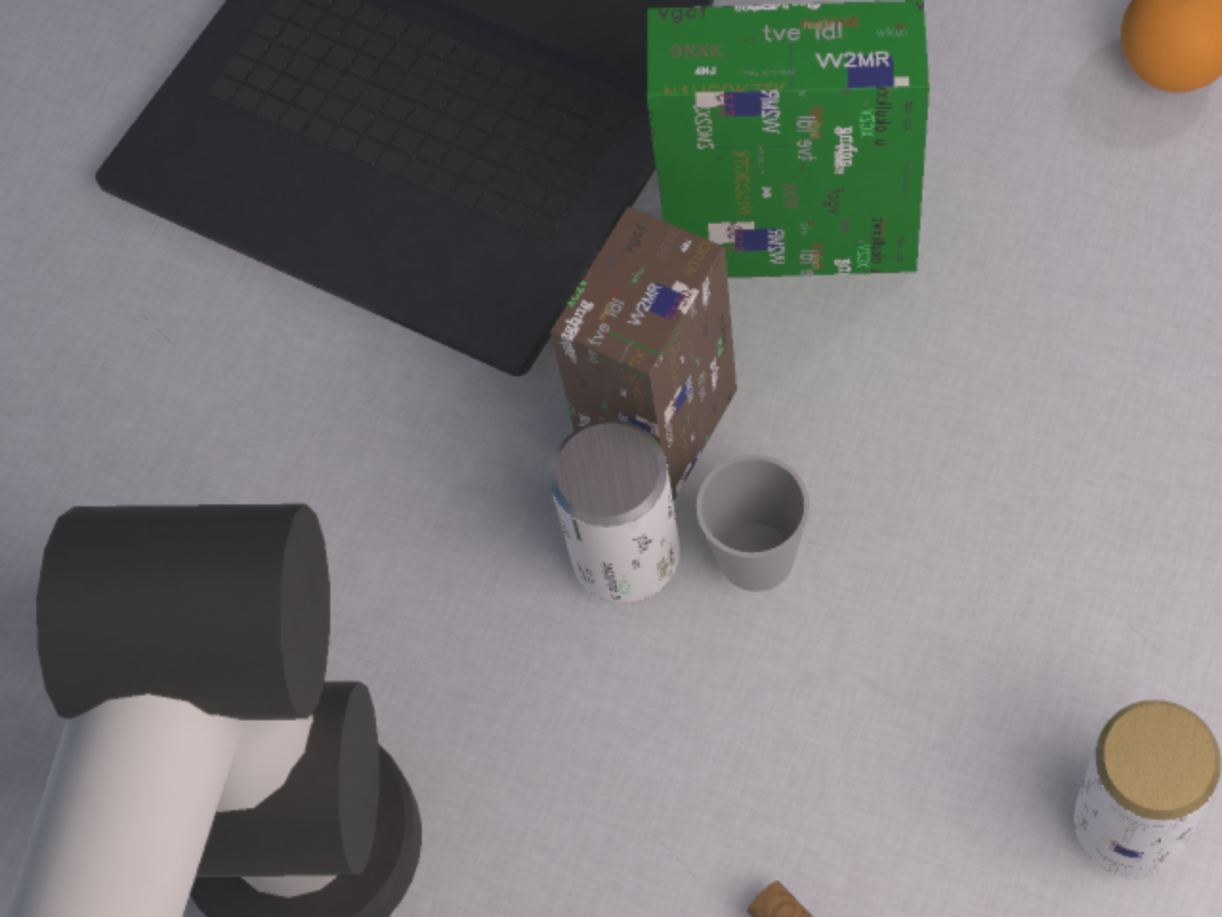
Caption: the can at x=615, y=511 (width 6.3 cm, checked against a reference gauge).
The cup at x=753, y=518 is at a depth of 131.5 cm.
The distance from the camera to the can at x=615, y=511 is 119.7 cm.
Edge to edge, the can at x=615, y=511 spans 6.3 cm.
